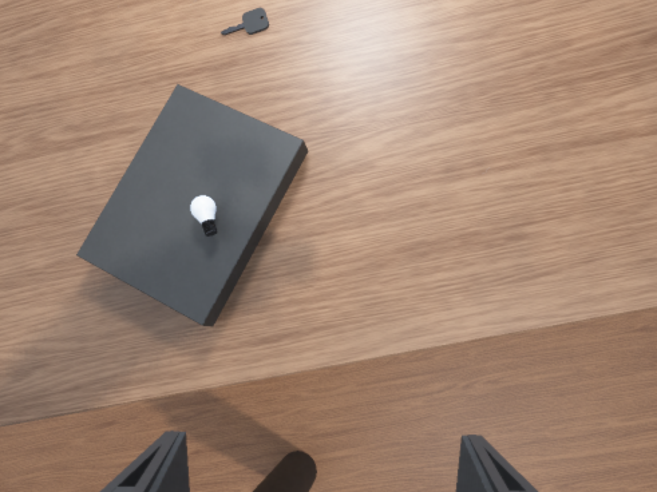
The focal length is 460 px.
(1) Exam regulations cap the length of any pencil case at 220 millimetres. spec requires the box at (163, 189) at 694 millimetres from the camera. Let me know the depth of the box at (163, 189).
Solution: The distance from the camera to the box at (163, 189) is 444 millimetres.
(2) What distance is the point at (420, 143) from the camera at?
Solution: Relative to the camera, the point at (420, 143) sits at a depth of 449 millimetres.
